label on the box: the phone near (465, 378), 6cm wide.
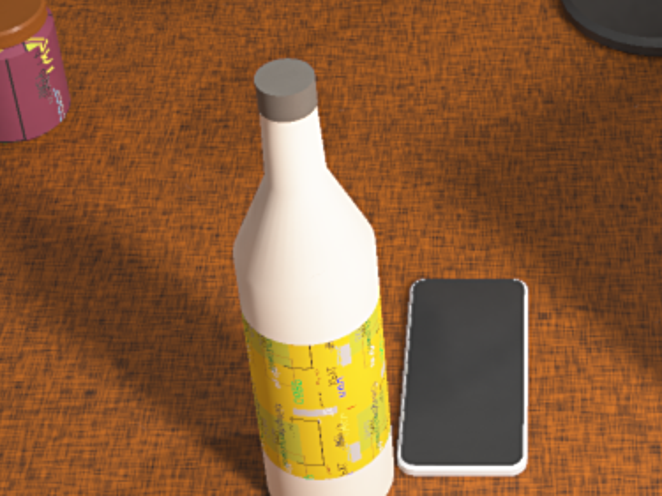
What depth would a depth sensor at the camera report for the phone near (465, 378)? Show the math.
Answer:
Physical size ≈ 6.0 cm (your figure)
Edge pixels: (403, 377), (526, 377)
Size in the image = 526 − 403 = 123 px
Focal length ≈ 1820 px
Distance = focal length × physical size / size in the image = 1820 × 6.0 / 123 = 88.8 cm
